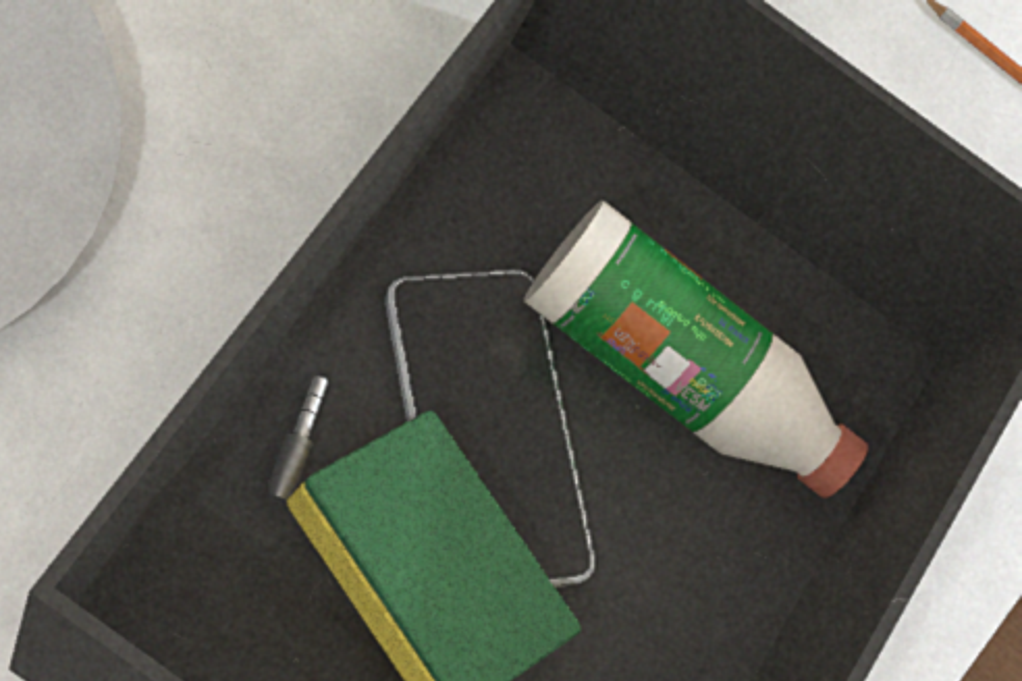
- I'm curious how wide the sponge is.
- roughly 7.3 cm
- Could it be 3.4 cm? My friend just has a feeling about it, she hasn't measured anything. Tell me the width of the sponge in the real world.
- Around 7.3 cm, I'd say.
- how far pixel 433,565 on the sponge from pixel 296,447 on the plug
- 7.9 cm or so.
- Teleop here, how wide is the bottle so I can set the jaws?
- Around 5.2 cm, I'd say.
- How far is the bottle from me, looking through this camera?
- The bottle sits about 78.7 cm away.
